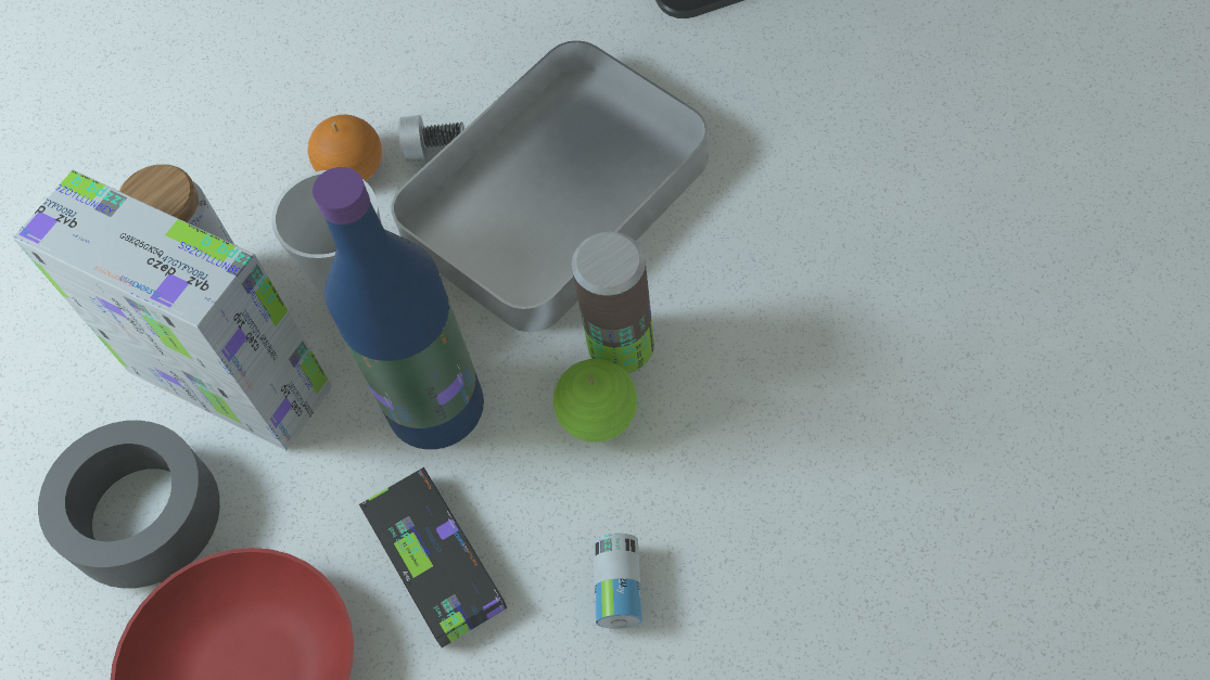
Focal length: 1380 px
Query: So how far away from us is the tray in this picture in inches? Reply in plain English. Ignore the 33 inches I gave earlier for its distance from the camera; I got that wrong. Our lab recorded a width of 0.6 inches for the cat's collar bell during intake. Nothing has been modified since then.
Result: The range from the camera to the tray is 46.4 inches.
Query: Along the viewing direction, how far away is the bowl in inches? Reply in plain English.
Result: The bowl sits 38.7 inches from the camera.
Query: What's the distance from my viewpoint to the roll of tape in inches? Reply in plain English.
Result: The camera sees the roll of tape at a depth of 40.6 inches.
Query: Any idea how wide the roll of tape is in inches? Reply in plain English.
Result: The width of the roll of tape is 4.9 inches.
